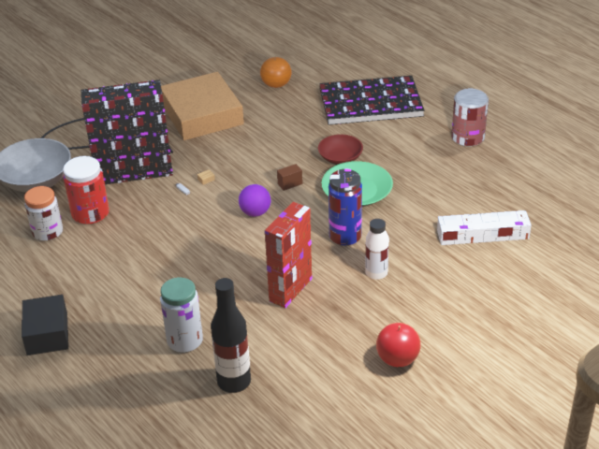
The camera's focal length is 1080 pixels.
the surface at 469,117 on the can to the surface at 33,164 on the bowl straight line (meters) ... 0.96
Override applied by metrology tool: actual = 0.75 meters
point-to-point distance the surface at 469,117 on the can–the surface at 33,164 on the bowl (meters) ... 0.75
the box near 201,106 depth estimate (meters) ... 1.93
